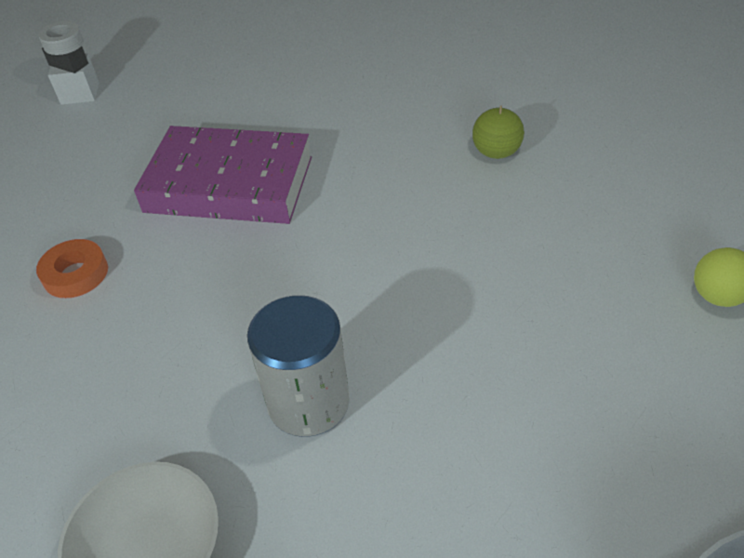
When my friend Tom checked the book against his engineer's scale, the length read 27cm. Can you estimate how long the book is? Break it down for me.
Real span: about 27.0 cm, as given
So the length is 27.0 cm.
